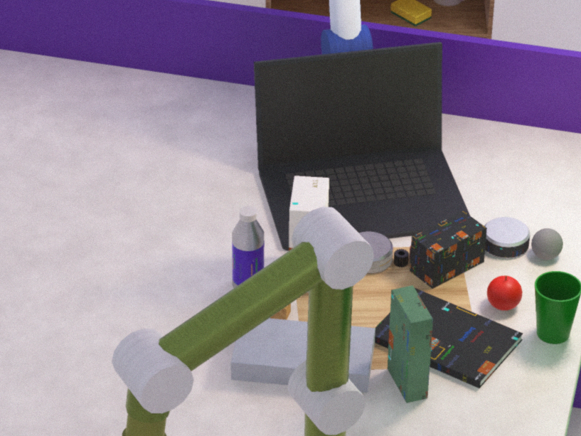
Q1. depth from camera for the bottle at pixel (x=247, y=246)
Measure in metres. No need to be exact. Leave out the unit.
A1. 3.8

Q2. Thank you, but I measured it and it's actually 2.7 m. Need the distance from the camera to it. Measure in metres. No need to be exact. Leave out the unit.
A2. 2.7

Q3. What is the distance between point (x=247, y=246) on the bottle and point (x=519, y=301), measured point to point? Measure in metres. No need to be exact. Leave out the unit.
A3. 0.3

